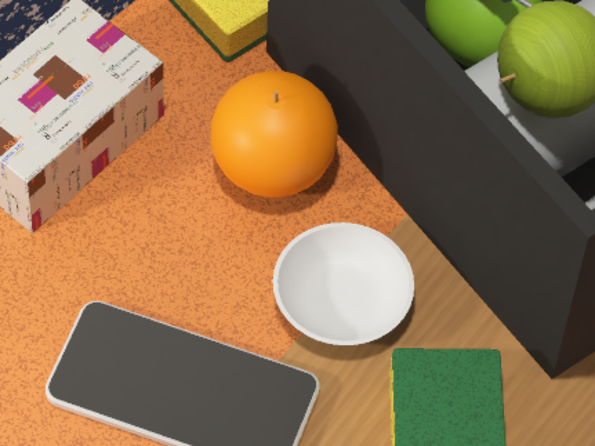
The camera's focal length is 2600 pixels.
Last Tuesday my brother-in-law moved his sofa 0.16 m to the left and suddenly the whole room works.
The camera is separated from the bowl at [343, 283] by 1.63 m.
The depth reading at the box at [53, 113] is 1.62 m.
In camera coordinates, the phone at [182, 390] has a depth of 1.58 m.
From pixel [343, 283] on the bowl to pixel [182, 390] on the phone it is 0.13 m.
